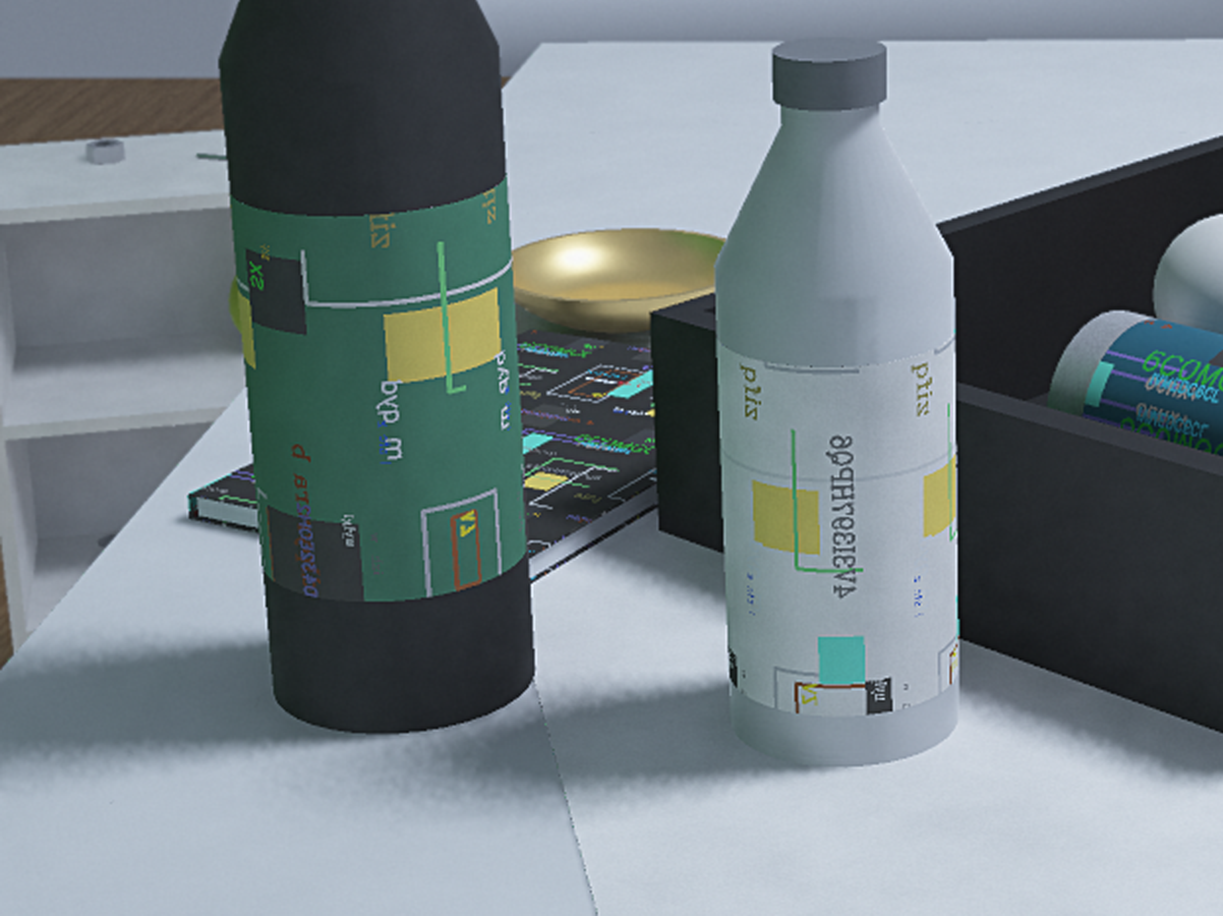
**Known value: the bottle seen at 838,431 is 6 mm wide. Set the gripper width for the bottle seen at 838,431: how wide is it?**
That 6 mm doesn't fit this picture. I'd estimate 6 cm.

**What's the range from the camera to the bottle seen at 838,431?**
77 cm

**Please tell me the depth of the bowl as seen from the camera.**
122 cm

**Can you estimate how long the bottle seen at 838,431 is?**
20 cm

